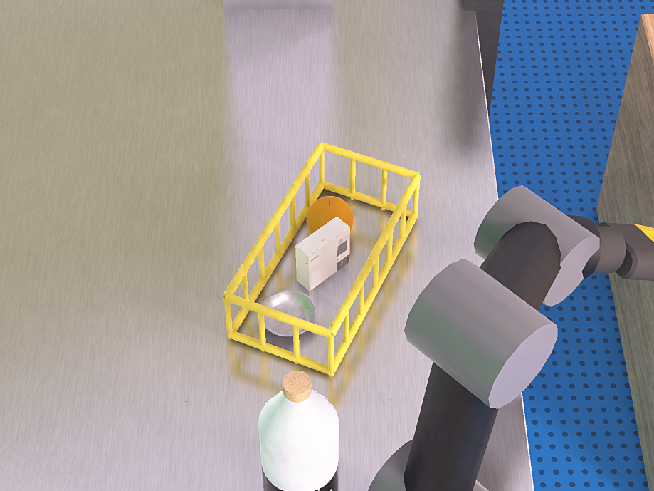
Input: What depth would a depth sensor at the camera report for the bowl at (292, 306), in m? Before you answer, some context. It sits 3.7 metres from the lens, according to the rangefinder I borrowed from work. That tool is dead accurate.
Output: You said it's 3.7 metres.
